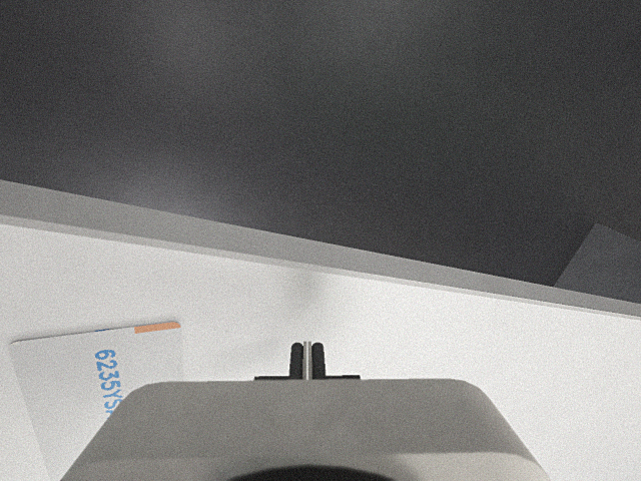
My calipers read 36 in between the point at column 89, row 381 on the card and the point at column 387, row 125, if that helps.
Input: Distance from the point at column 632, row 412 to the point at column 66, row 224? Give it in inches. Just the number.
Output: 19.9
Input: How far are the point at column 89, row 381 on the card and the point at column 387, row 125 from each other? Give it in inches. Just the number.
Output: 36
